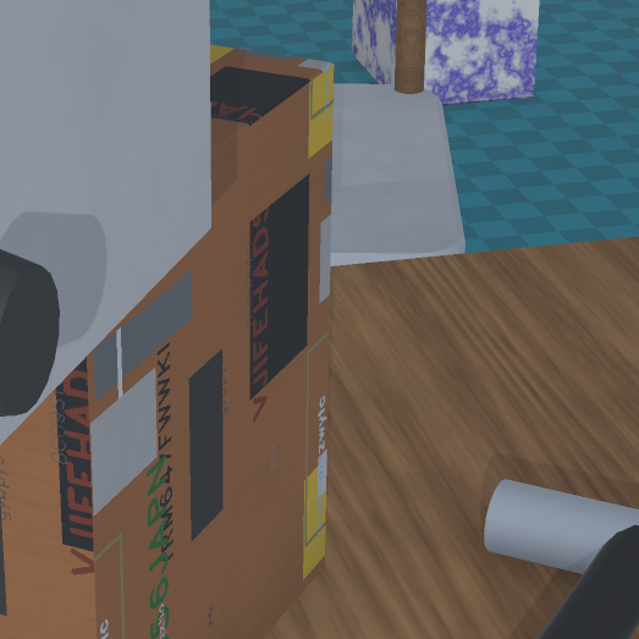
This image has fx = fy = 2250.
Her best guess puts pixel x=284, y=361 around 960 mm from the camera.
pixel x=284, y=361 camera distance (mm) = 736
